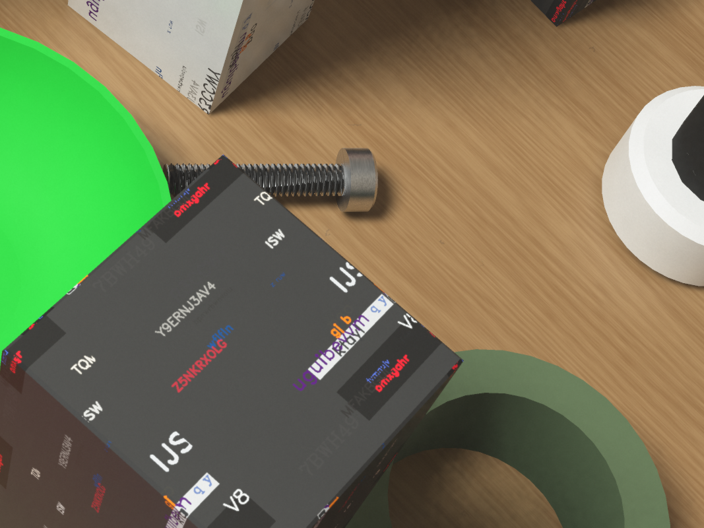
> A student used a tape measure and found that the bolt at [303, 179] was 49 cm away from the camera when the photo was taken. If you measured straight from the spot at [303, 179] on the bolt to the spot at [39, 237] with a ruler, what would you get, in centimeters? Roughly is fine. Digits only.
8
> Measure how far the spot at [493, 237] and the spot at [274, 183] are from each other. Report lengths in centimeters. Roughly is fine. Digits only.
7
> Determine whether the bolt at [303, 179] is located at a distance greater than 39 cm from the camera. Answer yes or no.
Yes.
